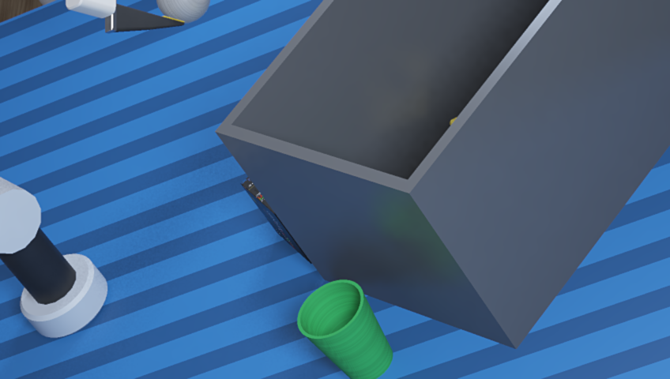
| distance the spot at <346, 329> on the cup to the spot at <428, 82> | 1 foot |
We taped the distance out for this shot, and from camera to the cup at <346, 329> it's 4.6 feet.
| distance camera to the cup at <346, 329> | 4.6 feet |
